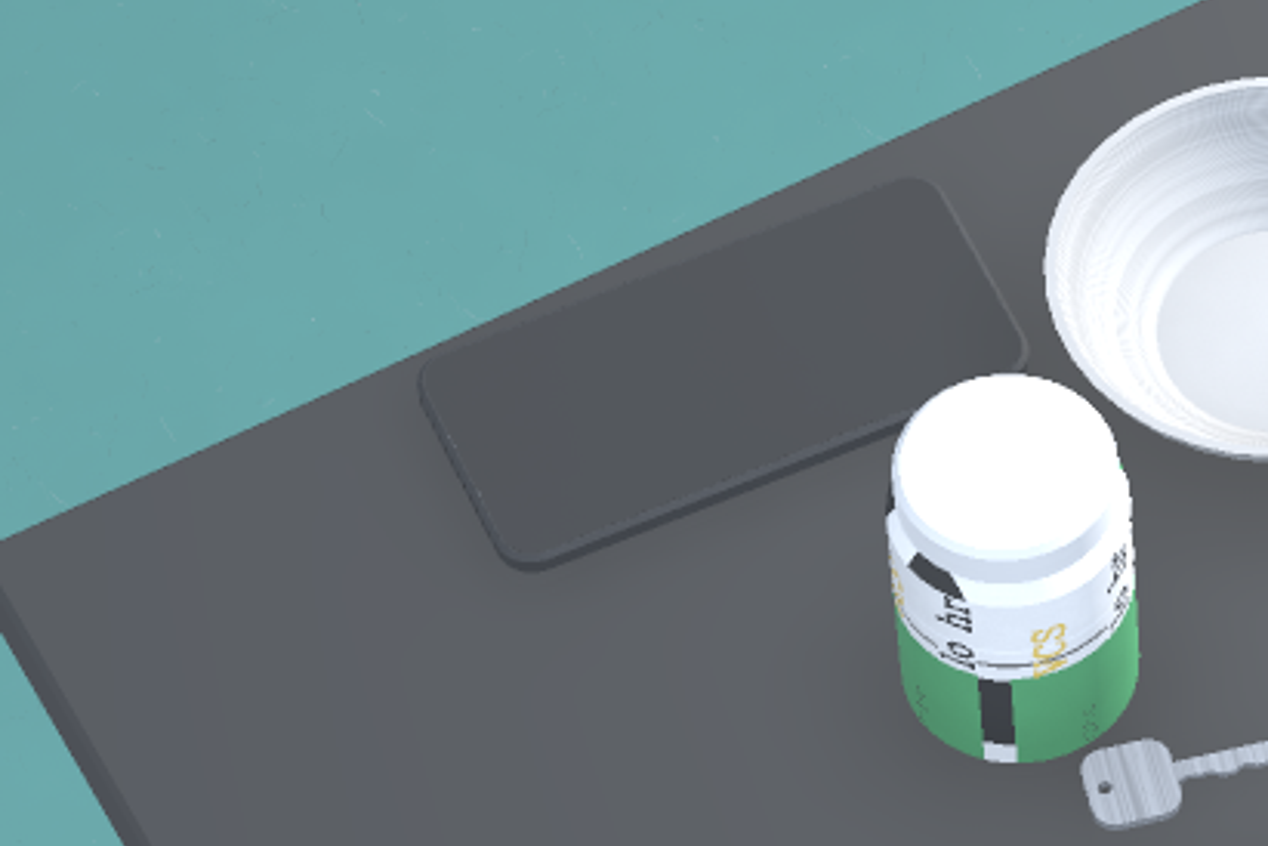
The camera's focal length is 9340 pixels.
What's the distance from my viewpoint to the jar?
I'd estimate 2.44m.
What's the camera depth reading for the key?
The key sits about 2.52m away.
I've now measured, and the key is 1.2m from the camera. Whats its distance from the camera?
It's 1.2m.
